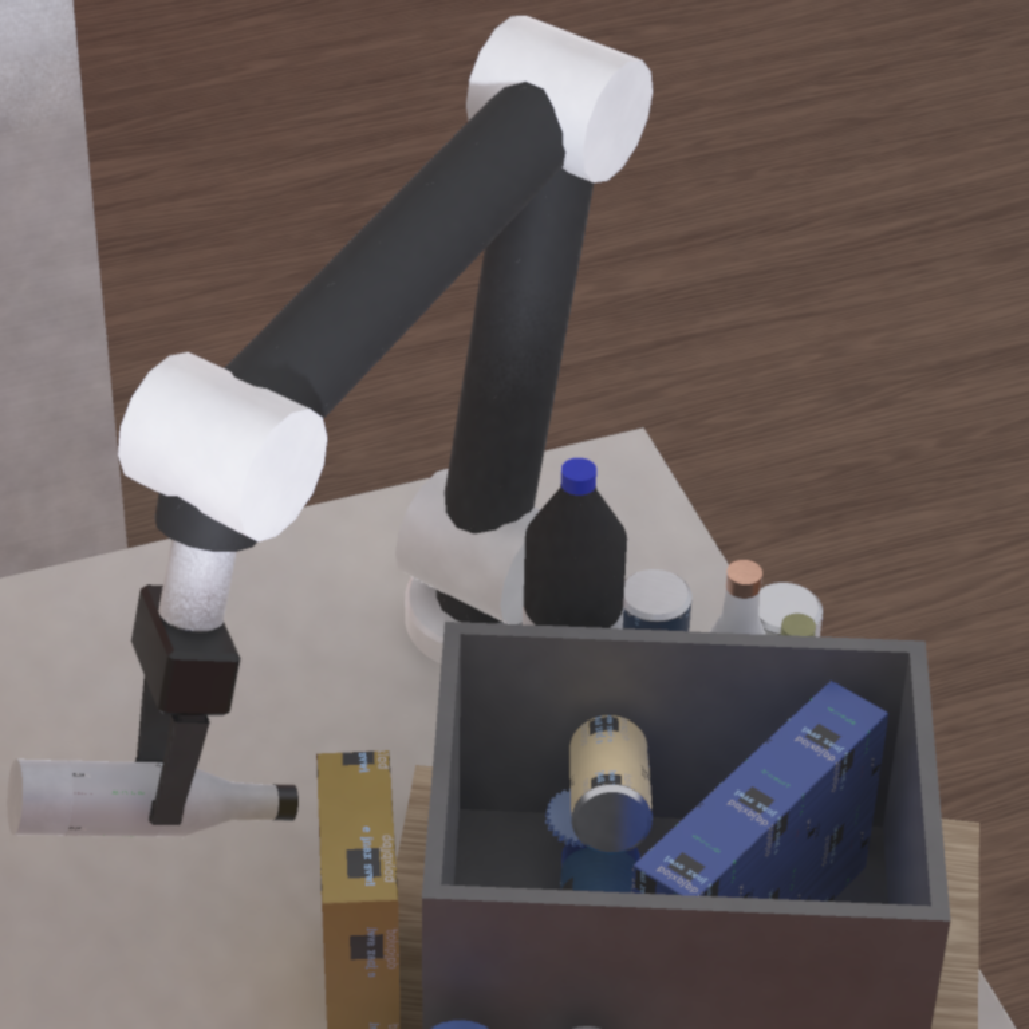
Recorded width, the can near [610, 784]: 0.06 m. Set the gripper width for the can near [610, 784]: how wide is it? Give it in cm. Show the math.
Real size = 6.0 cm (given)
There's nothing to calculate: the width is 6.0 cm.
